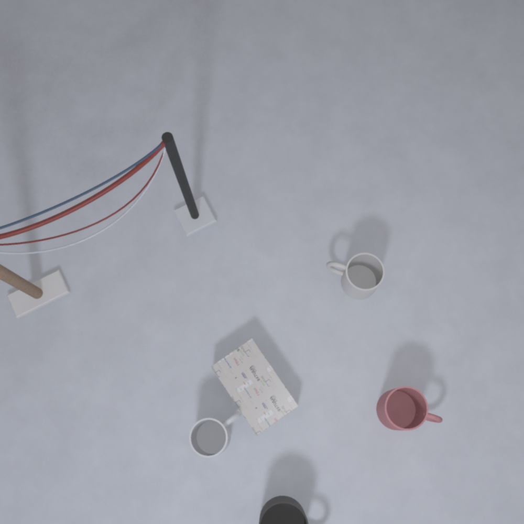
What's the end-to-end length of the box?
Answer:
0.15 metres
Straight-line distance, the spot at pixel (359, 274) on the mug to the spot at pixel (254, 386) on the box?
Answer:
0.31 metres
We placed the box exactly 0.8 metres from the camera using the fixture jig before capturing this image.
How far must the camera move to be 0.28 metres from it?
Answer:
0.52 metres
